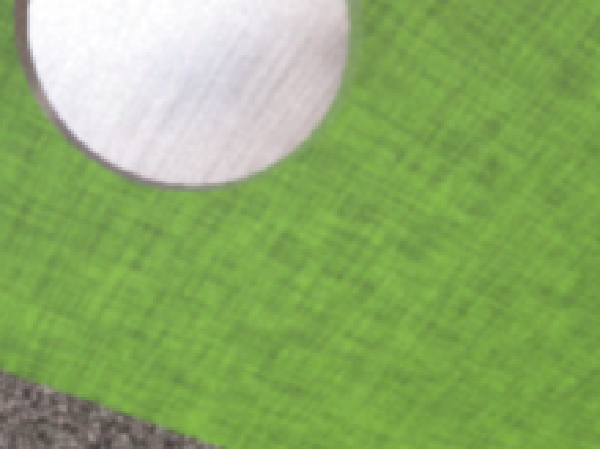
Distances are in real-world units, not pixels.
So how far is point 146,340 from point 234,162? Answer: 181 millimeters.
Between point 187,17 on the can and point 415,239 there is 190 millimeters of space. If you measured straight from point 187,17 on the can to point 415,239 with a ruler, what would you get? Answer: 190 millimeters.
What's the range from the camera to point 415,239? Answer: 315 millimeters.
